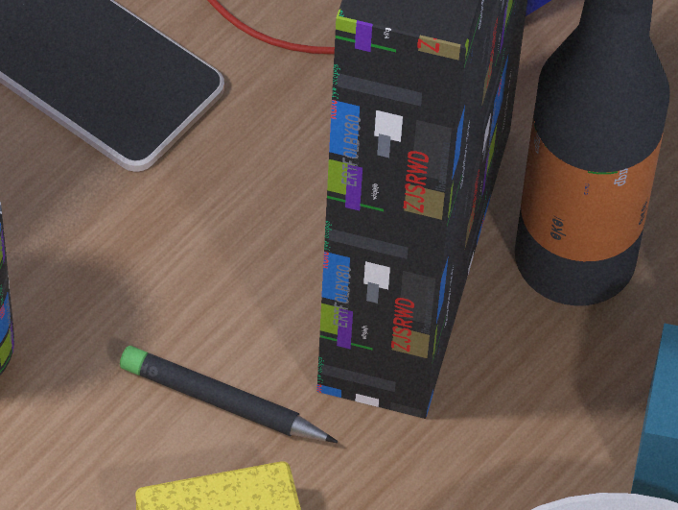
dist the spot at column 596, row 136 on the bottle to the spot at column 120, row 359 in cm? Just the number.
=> 26
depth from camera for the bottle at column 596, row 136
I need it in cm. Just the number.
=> 144
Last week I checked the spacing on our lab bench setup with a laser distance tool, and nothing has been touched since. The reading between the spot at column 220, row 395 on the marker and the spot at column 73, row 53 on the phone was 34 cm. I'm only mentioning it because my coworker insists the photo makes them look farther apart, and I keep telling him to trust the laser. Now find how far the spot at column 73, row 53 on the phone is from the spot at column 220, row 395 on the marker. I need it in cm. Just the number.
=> 34
